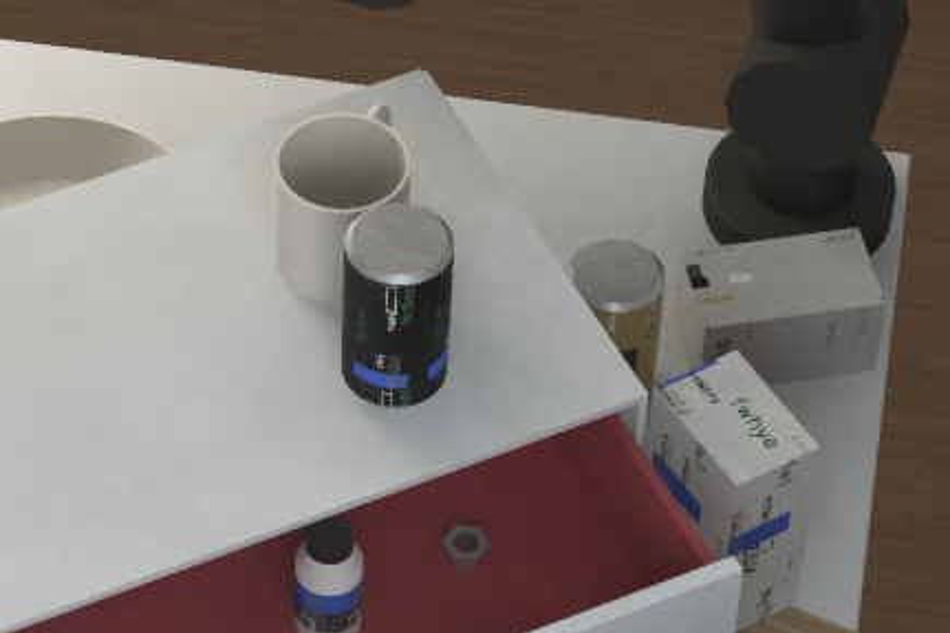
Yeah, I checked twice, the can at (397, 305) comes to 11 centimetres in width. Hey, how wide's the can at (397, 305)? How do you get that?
True size = 11.0 cm, as given
There's nothing to calculate: the width is 11.0 cm.
